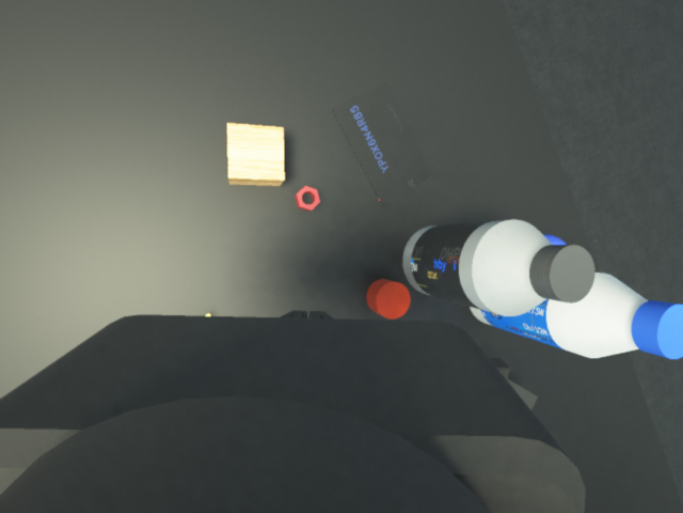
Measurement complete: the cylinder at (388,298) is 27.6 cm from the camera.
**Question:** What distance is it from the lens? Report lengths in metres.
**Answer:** Depth: 0.276 m.

